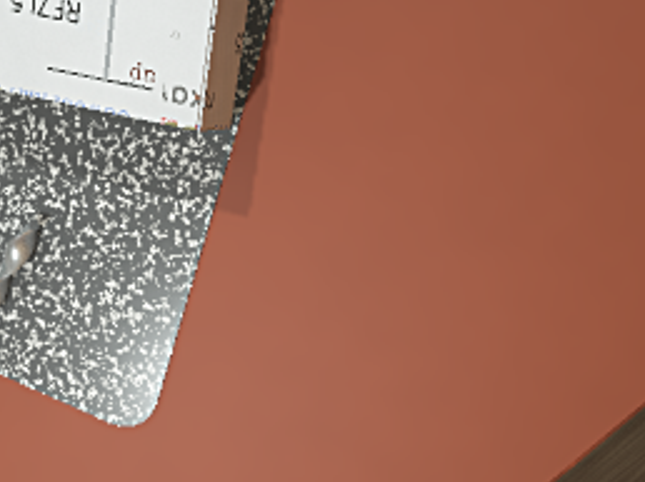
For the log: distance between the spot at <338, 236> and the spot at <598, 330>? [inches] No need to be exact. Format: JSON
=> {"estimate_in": 4}
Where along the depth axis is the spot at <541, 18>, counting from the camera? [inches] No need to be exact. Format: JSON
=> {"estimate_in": 10}
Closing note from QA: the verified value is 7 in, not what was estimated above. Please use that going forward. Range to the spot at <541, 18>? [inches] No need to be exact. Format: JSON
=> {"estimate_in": 7}
